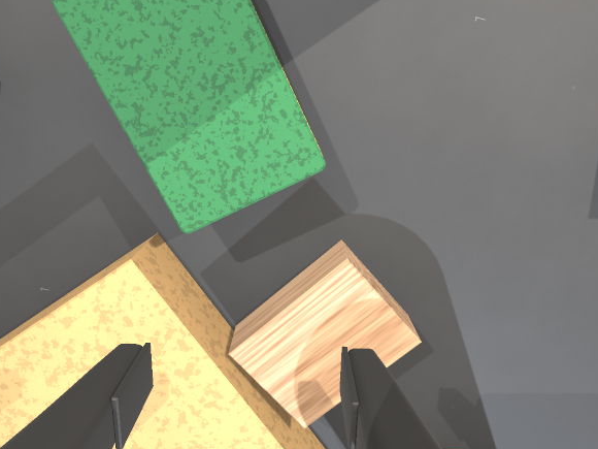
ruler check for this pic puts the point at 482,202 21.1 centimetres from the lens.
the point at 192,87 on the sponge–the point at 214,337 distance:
10.8 centimetres.
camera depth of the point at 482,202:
21.1 centimetres.
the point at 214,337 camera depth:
20.6 centimetres.
